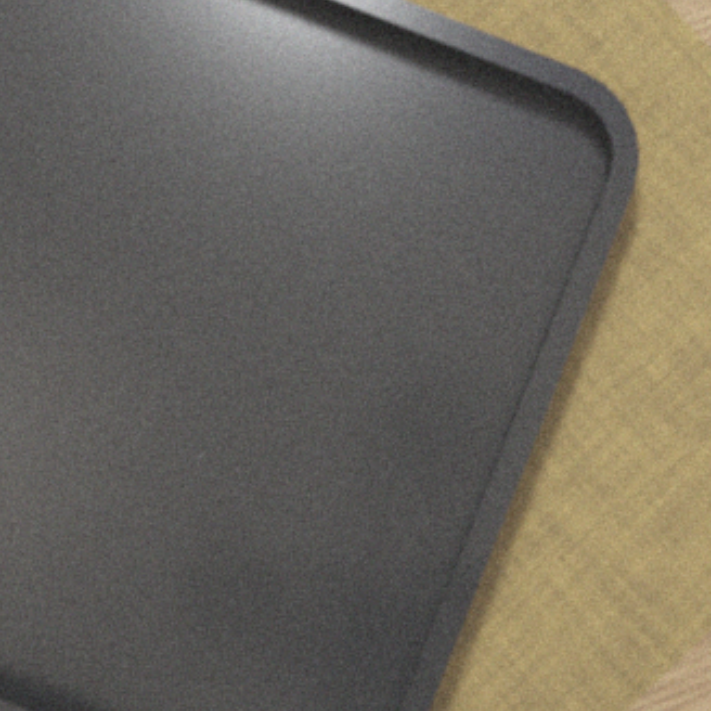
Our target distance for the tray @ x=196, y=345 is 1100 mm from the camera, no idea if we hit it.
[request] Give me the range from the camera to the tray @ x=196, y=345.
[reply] 241 mm
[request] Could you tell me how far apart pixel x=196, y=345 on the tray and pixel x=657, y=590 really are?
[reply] 147 mm
